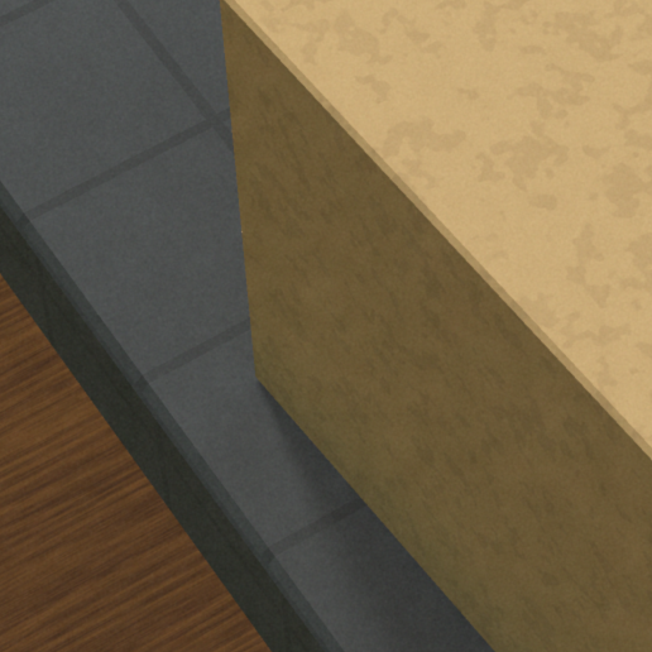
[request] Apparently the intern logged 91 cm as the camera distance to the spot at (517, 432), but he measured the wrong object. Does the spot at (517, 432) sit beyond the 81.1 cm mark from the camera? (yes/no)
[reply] no
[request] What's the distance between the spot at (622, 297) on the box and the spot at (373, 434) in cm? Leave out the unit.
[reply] 8.4
